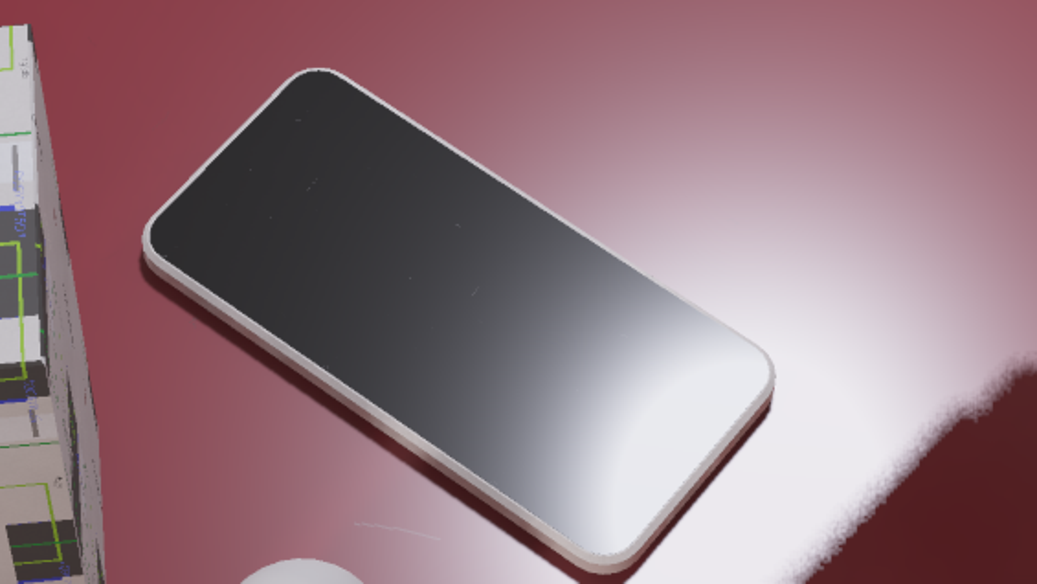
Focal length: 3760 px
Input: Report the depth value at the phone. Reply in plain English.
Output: I'd estimate 977 millimeters.
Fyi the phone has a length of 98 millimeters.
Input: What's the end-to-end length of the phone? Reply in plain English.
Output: 98 millimeters end to end.
